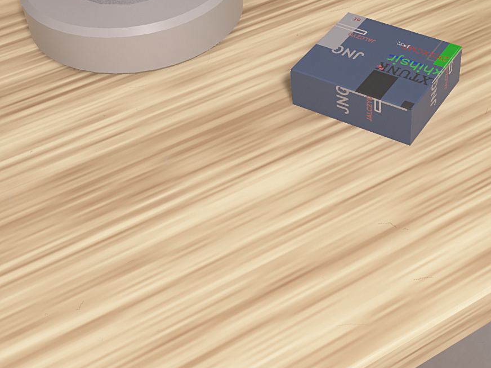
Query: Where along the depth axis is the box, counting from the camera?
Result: 496 millimeters
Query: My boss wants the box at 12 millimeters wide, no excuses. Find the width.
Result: 86 millimeters
